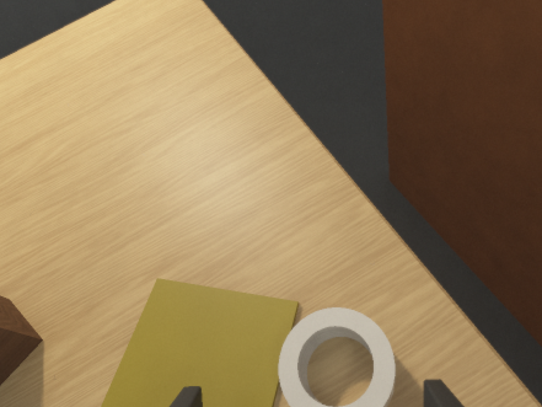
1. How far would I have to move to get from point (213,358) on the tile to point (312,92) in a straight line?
1143 millimeters.
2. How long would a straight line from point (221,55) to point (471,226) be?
573 millimeters.
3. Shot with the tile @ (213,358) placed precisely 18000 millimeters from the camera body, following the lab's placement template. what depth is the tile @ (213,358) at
18000 millimeters can't be right. It looks like about 183 millimeters.
